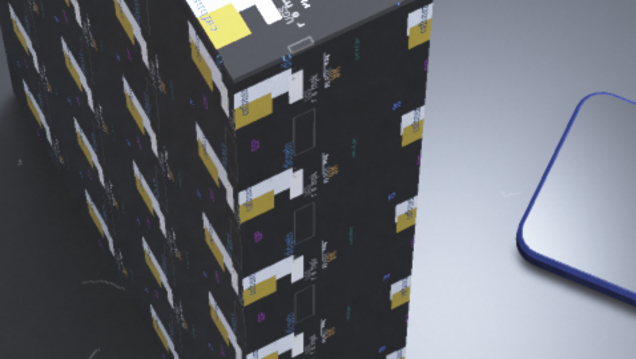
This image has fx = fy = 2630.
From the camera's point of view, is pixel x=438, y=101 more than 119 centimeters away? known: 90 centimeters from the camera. no
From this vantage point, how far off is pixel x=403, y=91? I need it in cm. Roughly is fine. about 64 centimeters
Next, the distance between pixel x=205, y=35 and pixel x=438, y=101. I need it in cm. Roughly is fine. about 31 centimeters
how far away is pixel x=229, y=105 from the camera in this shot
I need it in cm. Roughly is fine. about 60 centimeters
